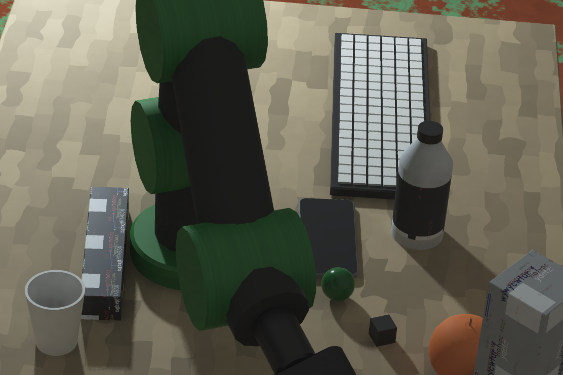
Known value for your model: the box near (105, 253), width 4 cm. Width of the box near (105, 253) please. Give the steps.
Real size = 4.0 cm (from the question)
Answer: 4.0 cm
